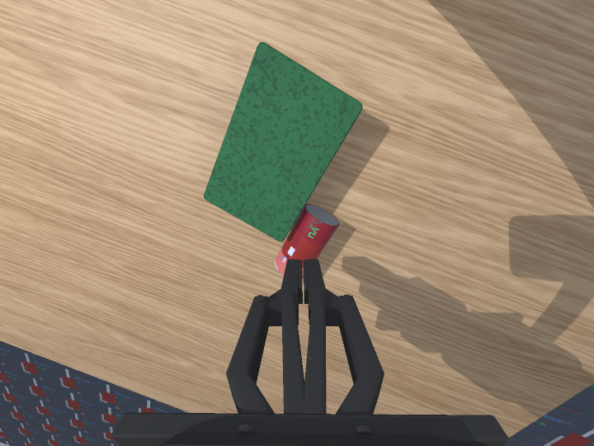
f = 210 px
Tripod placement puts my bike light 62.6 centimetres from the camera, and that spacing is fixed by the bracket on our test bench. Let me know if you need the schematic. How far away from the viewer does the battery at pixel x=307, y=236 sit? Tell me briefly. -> Looks like 16.9 centimetres.
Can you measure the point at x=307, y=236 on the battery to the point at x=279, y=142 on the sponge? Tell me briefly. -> Roughly 7.3 centimetres.
